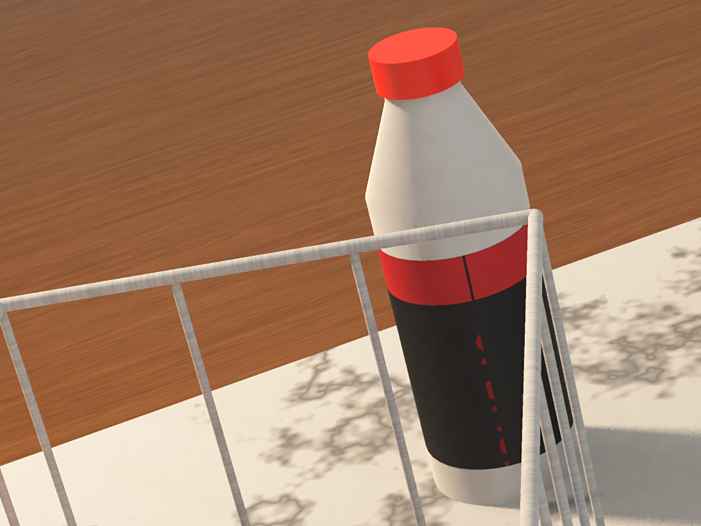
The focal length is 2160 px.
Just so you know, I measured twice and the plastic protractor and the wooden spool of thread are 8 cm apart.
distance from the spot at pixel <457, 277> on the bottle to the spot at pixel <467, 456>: 7.1 cm
